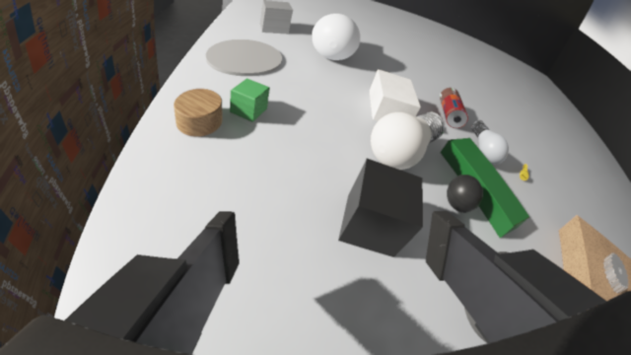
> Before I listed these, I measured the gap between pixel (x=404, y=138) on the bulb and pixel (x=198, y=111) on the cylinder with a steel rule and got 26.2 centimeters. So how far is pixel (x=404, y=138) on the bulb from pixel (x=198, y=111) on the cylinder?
26.2 centimeters.
